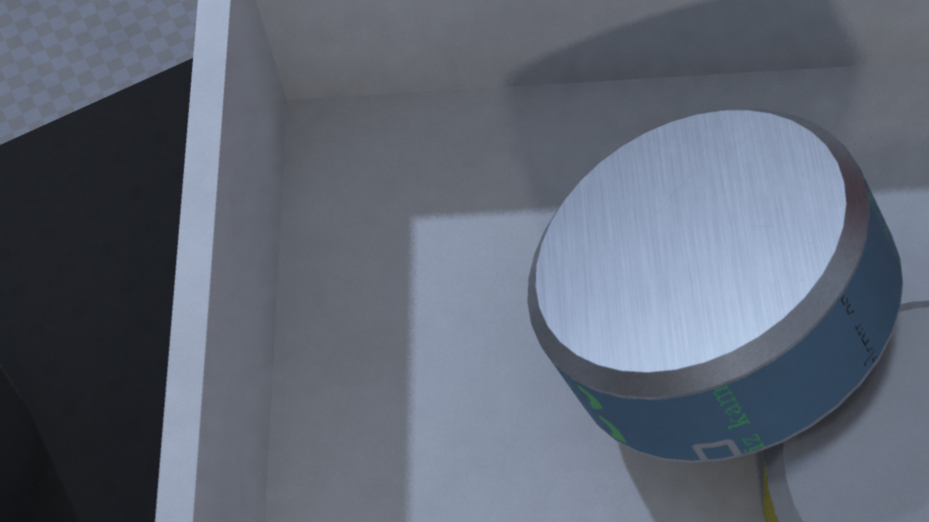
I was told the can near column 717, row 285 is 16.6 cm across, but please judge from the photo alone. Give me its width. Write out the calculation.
Depth ≈ 47.0 cm
Endpoints: (568, 385), (867, 185)
Size in pixels = √((867 - 568)² + (385 - 185)²) = 360 px
Focal length ≈ 2060 px
Real size = depth × size in pixels / focal length = 47.0 × 360 / 2060 = 8.2 cm
